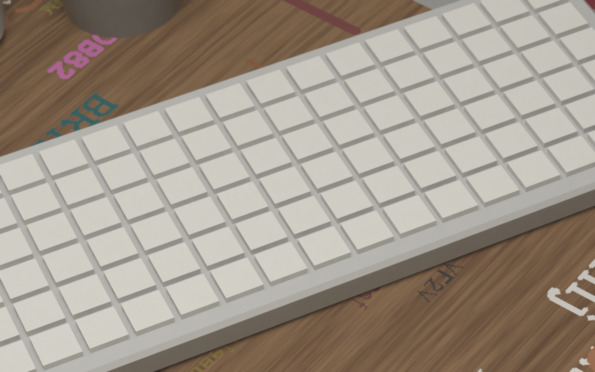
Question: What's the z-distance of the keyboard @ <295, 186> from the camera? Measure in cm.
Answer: 87 cm from the camera.

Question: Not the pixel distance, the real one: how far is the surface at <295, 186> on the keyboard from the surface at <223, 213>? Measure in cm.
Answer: Approximately 3.2 cm.

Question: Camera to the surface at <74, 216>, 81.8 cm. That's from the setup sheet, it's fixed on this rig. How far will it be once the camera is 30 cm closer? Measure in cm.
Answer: That comes to 51.8 cm.

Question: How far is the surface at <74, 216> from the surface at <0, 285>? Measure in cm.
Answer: 4.1 cm

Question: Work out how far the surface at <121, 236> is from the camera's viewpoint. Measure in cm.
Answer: 80.9 cm from the camera.

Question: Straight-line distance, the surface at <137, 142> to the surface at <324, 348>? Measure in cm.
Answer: It comes to 12.2 cm.

